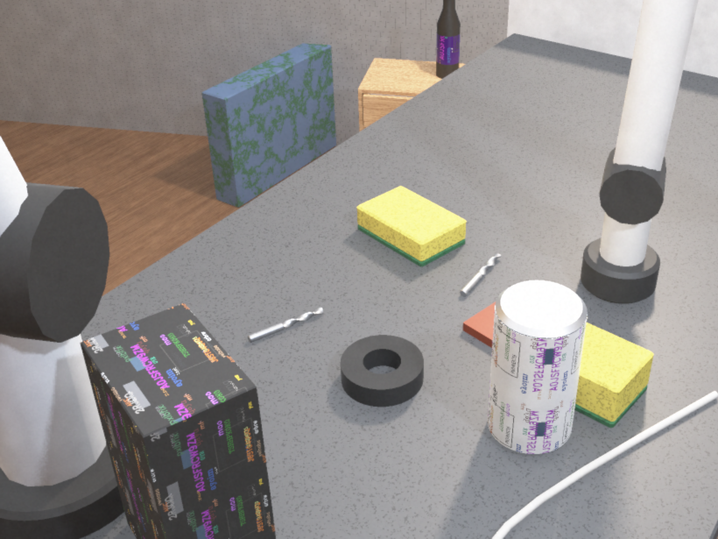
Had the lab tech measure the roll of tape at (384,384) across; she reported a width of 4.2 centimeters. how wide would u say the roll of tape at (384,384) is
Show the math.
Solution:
Physical span = 4.2 cm (your figure)
So the width is 4.2 cm.
